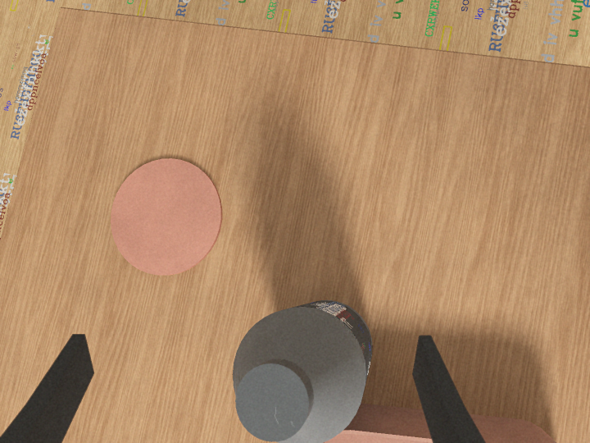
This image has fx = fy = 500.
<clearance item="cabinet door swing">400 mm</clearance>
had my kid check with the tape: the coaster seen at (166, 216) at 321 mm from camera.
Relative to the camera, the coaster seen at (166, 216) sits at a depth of 321 mm.
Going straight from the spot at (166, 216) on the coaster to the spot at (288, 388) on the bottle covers 193 mm.
